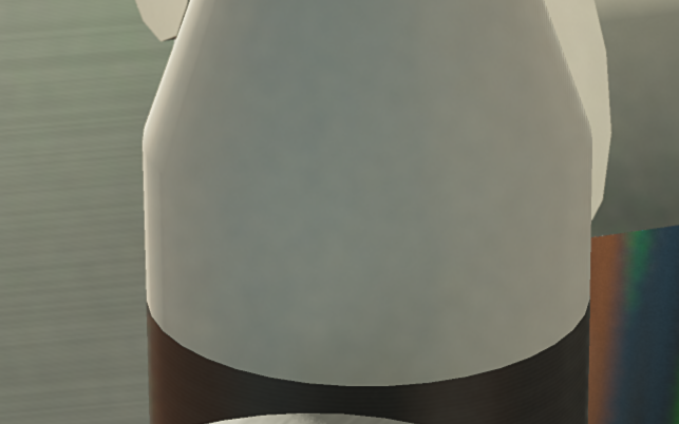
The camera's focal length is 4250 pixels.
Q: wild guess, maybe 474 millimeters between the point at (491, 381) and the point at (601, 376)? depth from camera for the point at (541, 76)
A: Approx. 552 millimeters.
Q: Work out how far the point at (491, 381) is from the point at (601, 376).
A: Approx. 697 millimeters.
